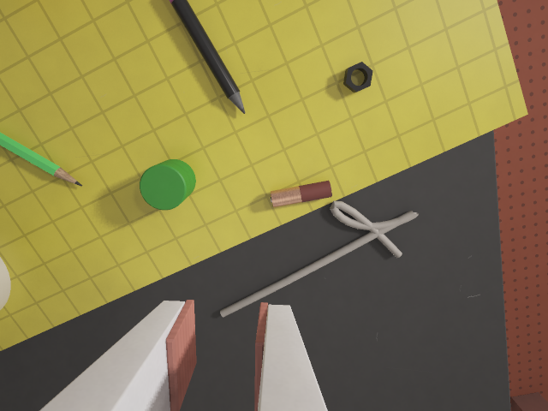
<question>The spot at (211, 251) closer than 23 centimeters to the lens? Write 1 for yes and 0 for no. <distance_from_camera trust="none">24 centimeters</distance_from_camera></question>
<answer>0</answer>
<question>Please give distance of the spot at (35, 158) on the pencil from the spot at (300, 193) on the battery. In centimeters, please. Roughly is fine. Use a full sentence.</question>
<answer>The segment joining the spot at (35, 158) on the pencil and the spot at (300, 193) on the battery has a length of 22 centimeters.</answer>
